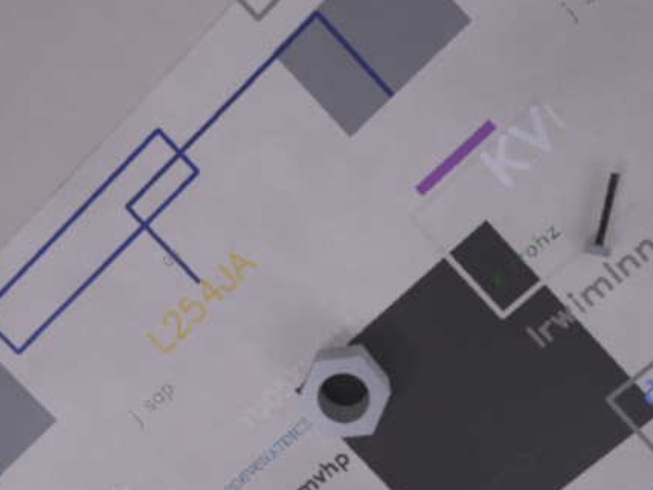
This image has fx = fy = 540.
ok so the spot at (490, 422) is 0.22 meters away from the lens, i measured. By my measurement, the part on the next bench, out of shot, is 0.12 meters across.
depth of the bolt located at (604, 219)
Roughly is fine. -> 0.2 meters
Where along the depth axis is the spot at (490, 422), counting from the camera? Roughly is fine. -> 0.22 meters
